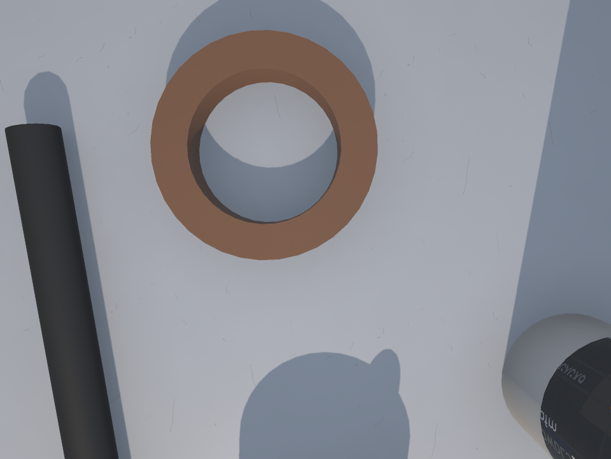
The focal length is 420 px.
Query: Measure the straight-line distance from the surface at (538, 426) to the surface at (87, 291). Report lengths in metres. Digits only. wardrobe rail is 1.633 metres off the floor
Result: 0.238
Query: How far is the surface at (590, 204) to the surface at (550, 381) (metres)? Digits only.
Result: 0.102
